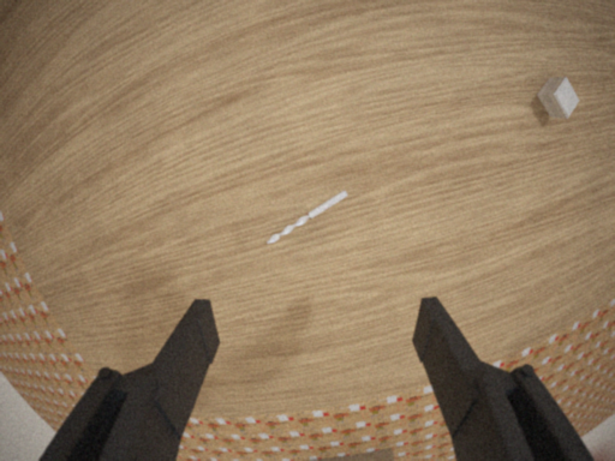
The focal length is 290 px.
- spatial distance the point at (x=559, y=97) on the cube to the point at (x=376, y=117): 14cm
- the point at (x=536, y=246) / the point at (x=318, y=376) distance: 24cm
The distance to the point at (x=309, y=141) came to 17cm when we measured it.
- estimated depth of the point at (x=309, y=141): 17cm
